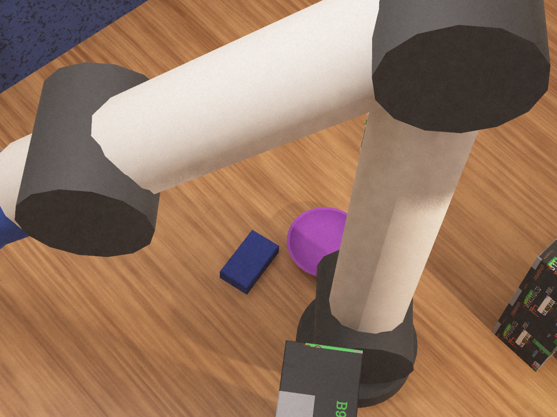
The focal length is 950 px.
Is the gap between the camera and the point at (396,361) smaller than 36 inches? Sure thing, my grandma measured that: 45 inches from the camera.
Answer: no
